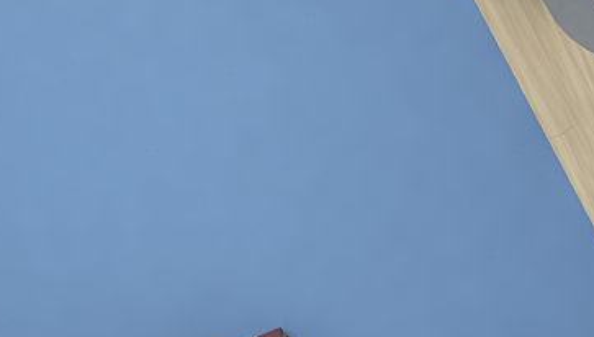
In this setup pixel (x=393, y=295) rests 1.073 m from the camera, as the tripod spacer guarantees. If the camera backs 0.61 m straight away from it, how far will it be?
1.683 m
